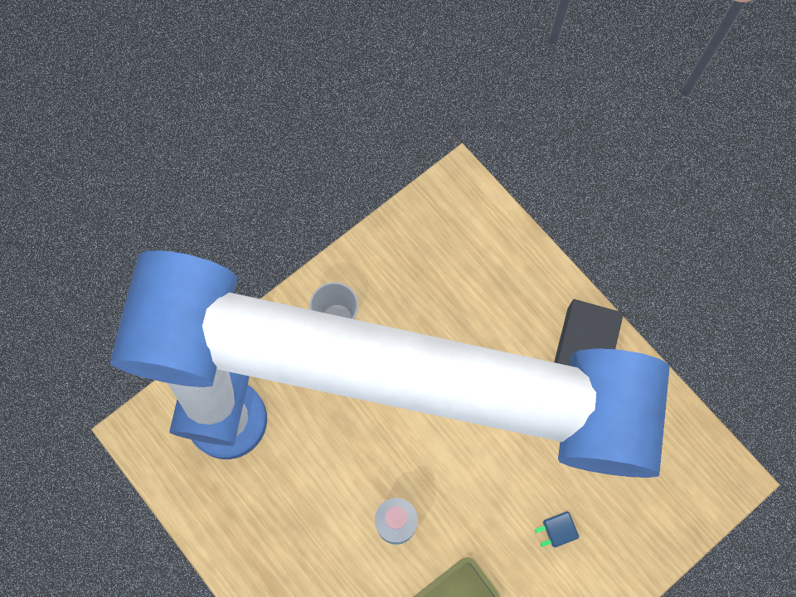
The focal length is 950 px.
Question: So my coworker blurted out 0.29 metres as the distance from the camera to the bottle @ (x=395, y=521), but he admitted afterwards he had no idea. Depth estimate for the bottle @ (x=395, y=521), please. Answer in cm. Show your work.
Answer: Physical size ≈ 6.0 cm
Edge pixels: (377, 530), (416, 511)
Apparent size = √((416 - 377)² + (530 - 511)²) = 43 px
Depth = focal length · physical size / apparent size = 950 · 6.0 / 43 = 132.6 cm
